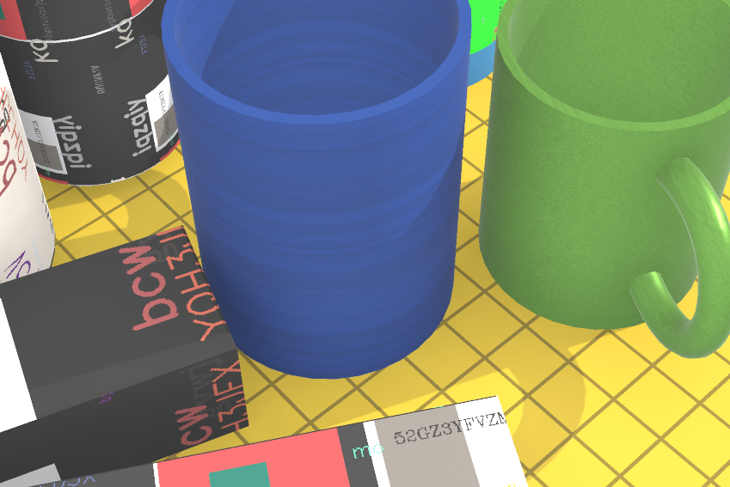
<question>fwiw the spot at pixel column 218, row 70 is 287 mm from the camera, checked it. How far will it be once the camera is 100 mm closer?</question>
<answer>It works out to 187 mm.</answer>
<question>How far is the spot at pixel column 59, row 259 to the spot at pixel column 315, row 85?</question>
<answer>83 mm</answer>
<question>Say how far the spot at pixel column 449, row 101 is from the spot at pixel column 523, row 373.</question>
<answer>It comes to 83 mm.</answer>
